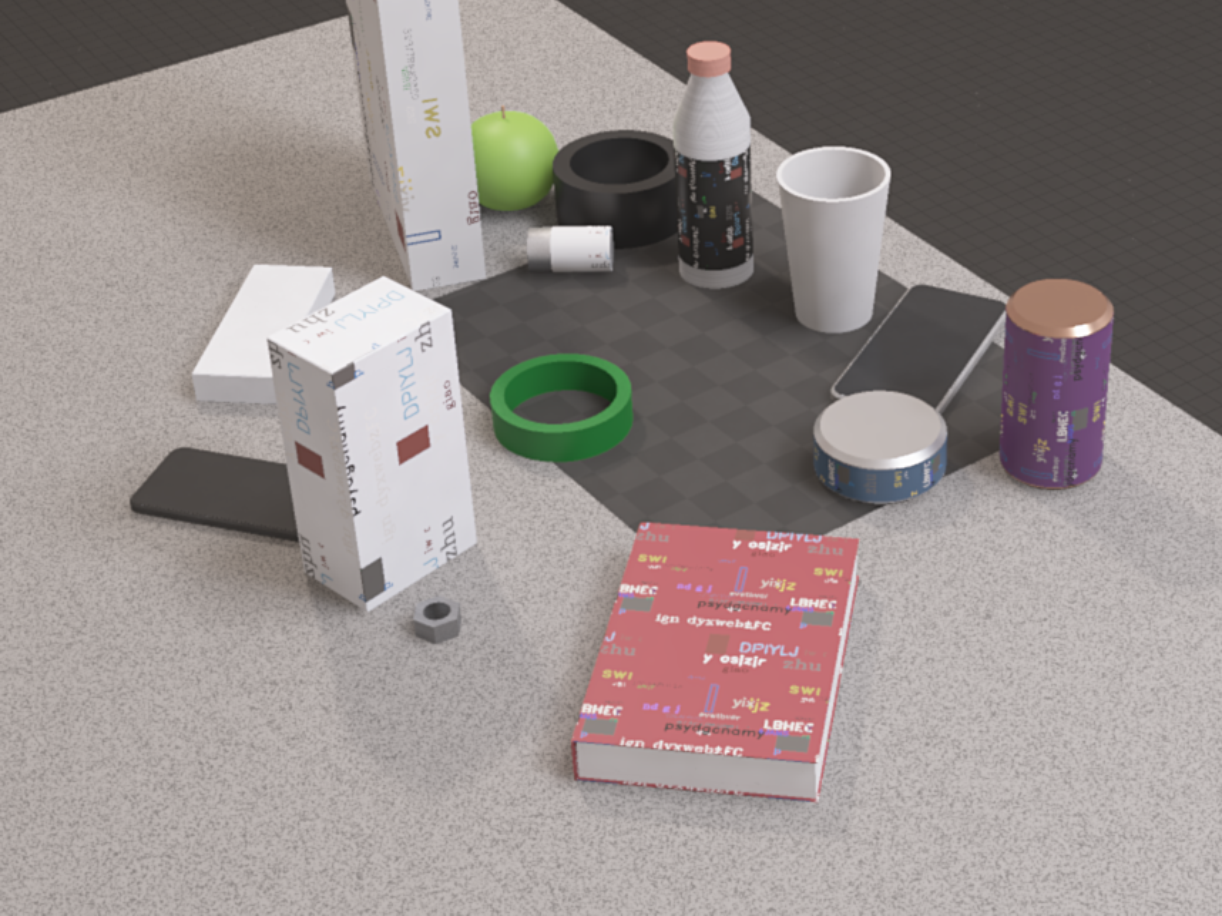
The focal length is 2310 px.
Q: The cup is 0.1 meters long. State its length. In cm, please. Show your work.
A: Actual size = 10.0 cm (from the question)
There's nothing to calculate: the length is 10.0 cm.
